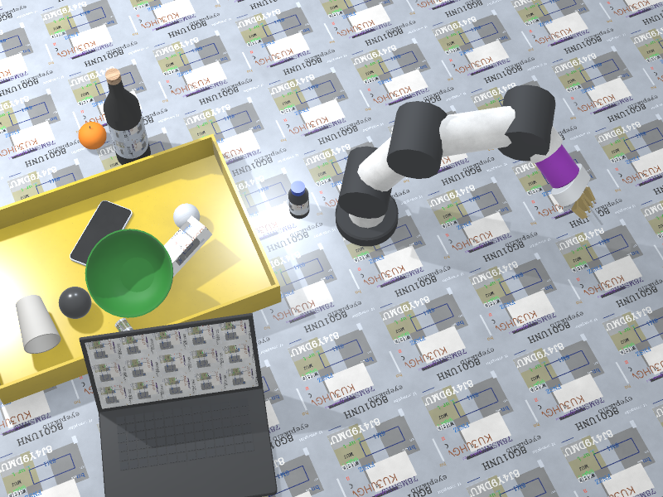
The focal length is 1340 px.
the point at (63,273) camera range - 2.83 m.
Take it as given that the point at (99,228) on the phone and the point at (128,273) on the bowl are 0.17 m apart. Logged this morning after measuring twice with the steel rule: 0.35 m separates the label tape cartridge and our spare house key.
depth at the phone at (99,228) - 2.88 m.
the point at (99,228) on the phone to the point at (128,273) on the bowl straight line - 0.17 m.
